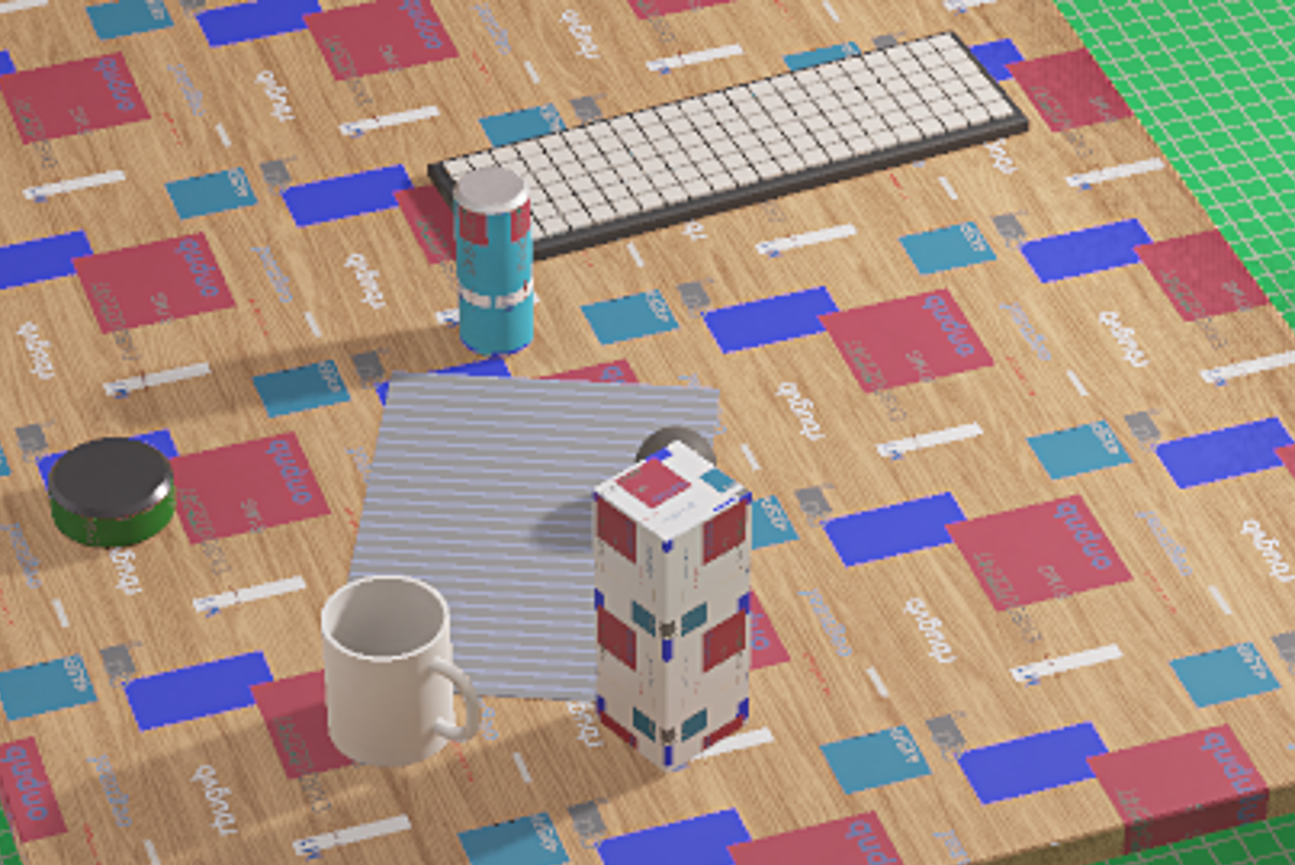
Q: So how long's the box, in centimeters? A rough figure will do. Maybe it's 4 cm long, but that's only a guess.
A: 21 cm
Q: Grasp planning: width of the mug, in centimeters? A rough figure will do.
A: 8 cm
